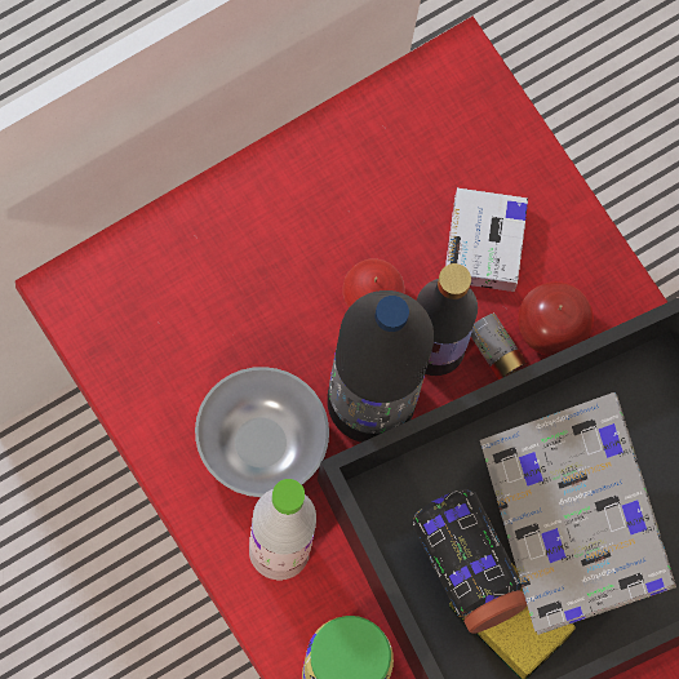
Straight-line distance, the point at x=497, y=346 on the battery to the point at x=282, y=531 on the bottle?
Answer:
34 centimetres.
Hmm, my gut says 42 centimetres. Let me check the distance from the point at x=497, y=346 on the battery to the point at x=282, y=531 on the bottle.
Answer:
34 centimetres.
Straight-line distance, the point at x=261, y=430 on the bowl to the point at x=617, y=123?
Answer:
118 centimetres.
